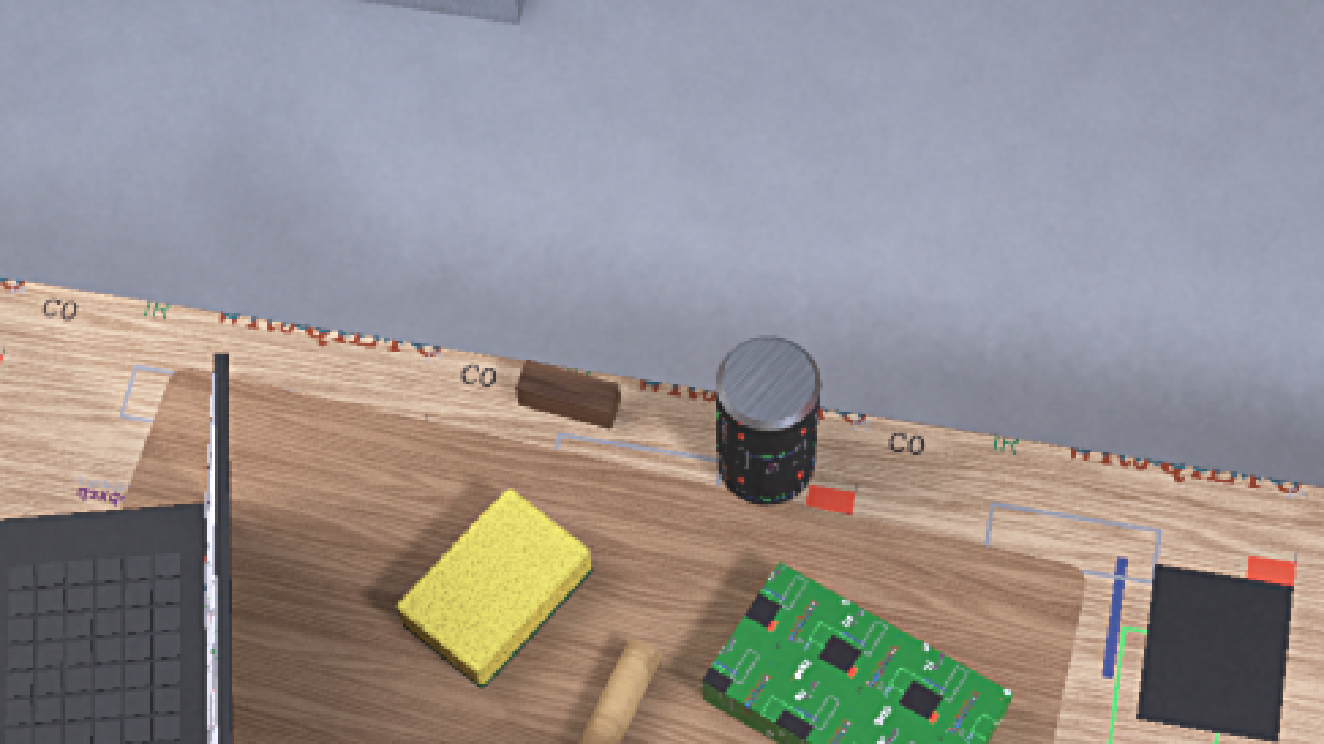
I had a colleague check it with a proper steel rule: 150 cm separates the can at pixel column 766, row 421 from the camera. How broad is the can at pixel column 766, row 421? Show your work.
Depth ≈ 150.0 cm, as given
Edge pixels: (717, 421), (815, 421)
Size in the image = 815 − 717 = 98 px
Focal length ≈ 2310 px
Physical size = depth × size in the image / focal length = 150.0 × 98 / 2310 = 6.4 cm
